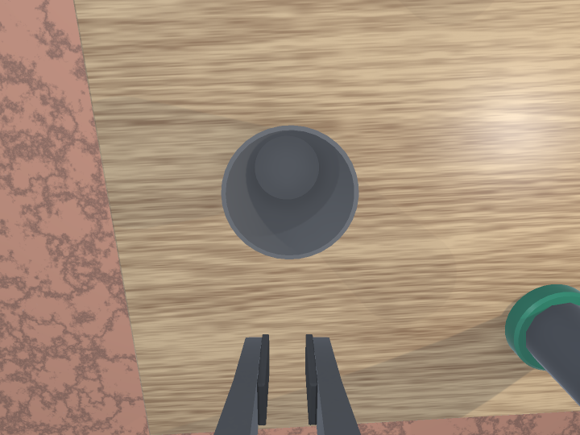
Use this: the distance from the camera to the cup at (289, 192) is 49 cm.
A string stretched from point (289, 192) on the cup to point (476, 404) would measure 41.3 cm.
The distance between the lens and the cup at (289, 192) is 49 cm.
